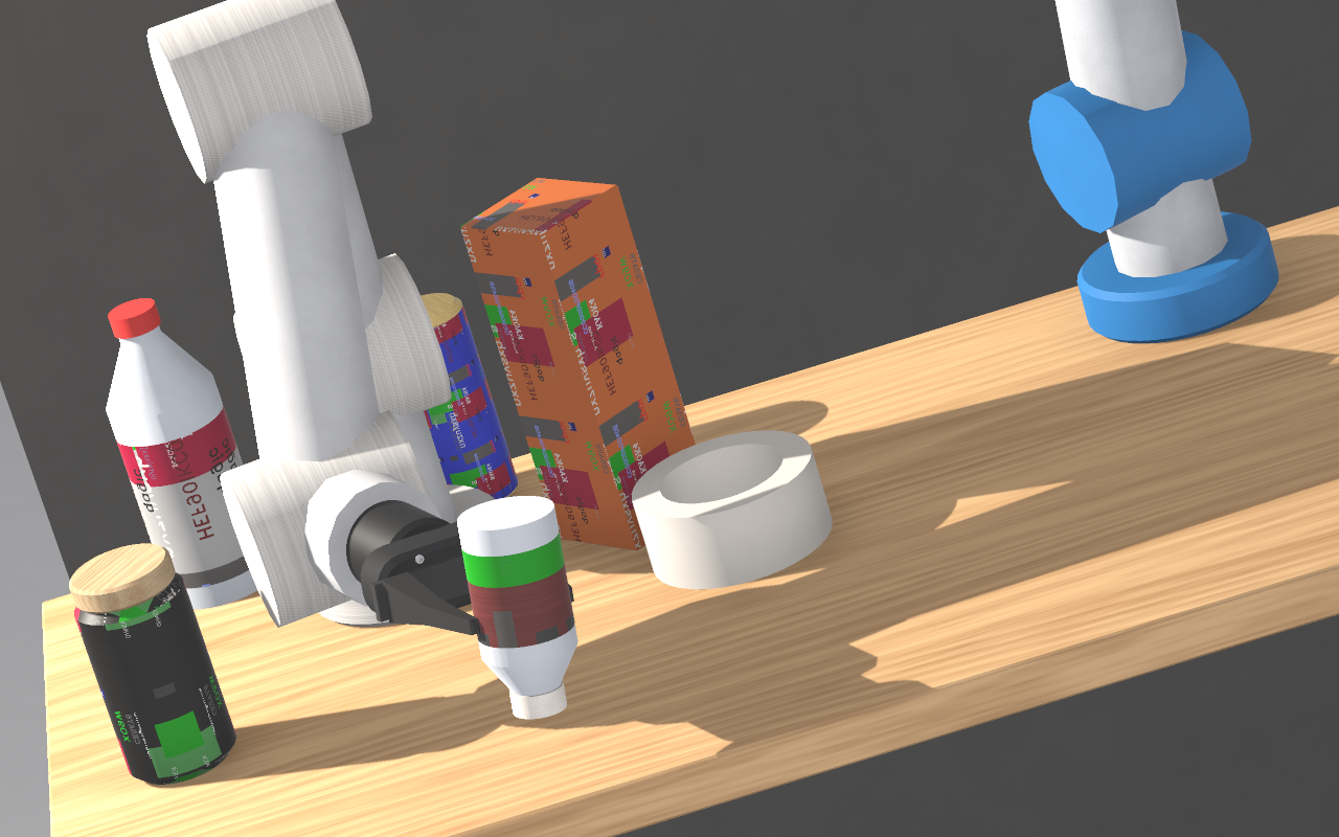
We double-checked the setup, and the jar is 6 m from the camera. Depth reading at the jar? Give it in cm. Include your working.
Distance from the camera ≈ 600.0 cm (as stated)
So the depth is 600.0 cm.
